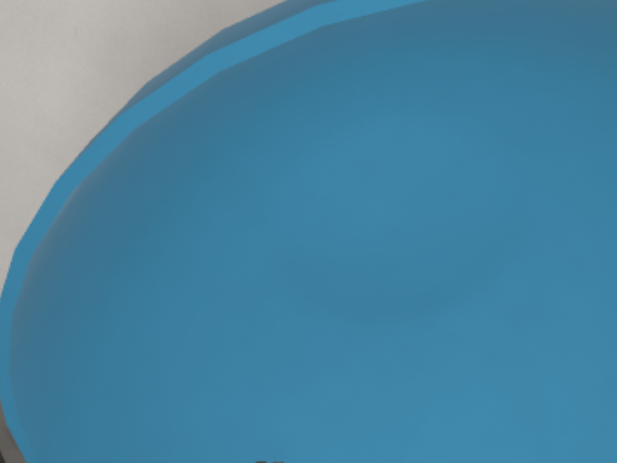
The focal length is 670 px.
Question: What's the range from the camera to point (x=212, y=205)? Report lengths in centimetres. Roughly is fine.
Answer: 19 cm from the camera.

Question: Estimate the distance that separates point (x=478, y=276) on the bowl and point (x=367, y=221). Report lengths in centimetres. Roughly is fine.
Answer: They're about 4 cm apart.

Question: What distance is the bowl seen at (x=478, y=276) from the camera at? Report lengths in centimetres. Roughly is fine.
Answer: Roughly 22 cm.

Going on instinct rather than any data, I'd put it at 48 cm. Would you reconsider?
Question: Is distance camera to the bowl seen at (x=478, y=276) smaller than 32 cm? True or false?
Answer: true

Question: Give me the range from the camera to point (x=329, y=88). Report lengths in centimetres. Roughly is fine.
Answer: Point (x=329, y=88) sits about 17 cm away.

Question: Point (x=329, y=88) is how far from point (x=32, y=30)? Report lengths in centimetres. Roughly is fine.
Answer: Somewhere around 8 cm.

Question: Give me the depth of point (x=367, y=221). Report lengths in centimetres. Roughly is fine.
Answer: Its depth is about 21 cm.

